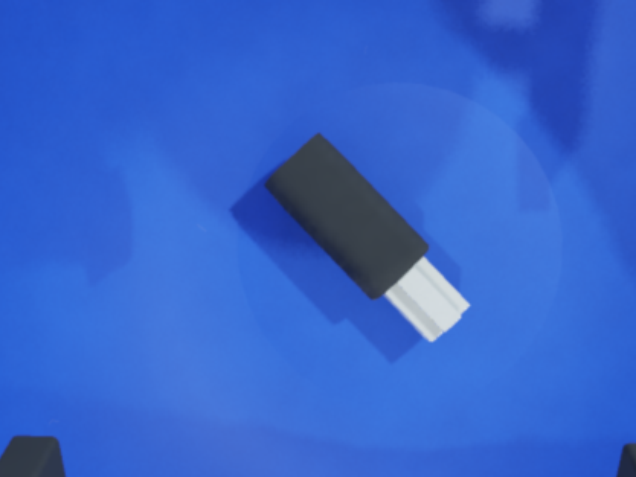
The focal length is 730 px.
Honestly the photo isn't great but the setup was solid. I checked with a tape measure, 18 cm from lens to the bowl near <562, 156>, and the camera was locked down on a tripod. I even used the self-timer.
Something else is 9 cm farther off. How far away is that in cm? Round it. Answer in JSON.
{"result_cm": 27}

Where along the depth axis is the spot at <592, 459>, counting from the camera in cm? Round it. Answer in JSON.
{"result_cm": 17}

